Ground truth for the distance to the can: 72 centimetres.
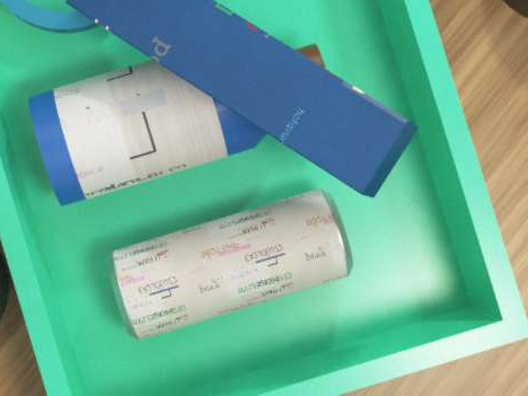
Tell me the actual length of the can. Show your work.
Distance from the camera = 72.0 cm, as given
Opposite edges: (116, 298), (344, 229)
Size in pixels = √((344 − 116)² + (298 − 229)²) = 238 px
Focal length ≈ 1290 px
True size = distance from the camera × size in pixels ÷ focal length = 72.0 × 238 ÷ 1290 = 13.3 cm
